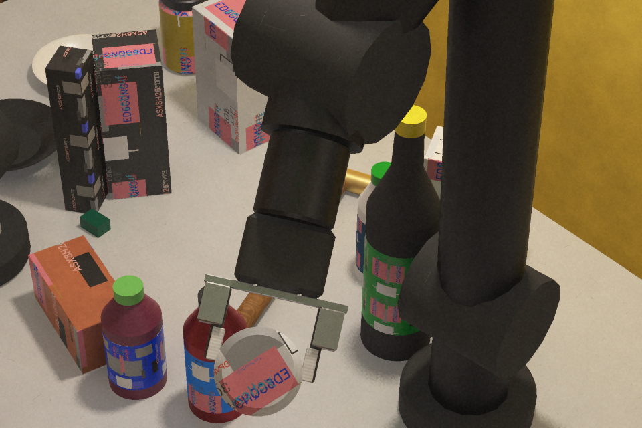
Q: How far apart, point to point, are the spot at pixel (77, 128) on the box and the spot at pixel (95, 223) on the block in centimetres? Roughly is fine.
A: I'd say 12 cm.
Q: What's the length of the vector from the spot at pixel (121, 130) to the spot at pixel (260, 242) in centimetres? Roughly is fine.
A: Just about 60 cm.
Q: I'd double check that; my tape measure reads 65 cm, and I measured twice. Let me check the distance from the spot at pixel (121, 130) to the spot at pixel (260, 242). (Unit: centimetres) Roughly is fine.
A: 65 cm, as you mentioned.
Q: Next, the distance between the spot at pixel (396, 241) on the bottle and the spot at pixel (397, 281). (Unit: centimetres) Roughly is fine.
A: Straight line: 6 cm.
